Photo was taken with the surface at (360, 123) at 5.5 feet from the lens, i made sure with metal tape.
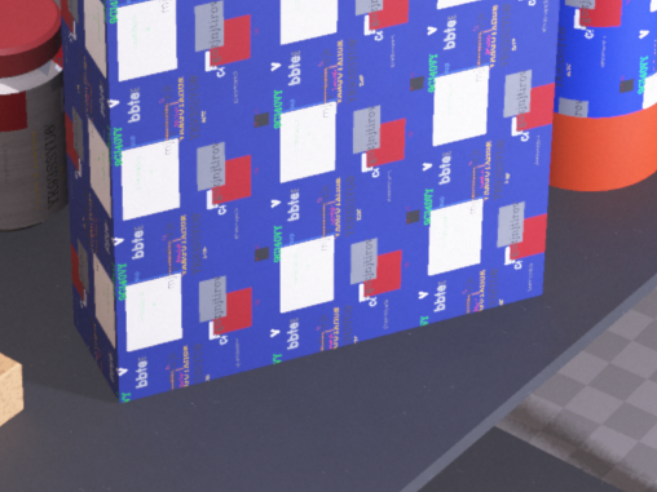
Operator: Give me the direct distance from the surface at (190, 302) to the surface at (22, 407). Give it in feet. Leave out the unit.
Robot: 0.3
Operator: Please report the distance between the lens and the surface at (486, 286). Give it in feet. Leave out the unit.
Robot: 5.8
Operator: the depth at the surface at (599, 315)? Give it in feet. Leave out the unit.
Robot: 5.8
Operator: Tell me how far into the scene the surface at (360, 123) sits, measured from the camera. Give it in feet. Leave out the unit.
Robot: 5.5
